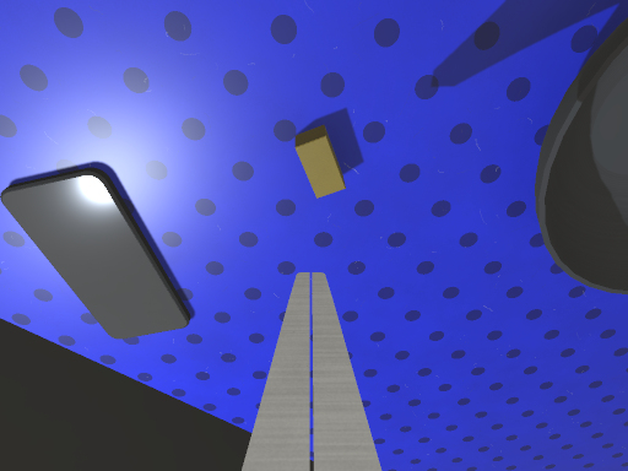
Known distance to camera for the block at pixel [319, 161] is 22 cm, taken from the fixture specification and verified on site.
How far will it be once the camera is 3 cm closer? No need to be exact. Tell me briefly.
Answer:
It works out to 19 cm.
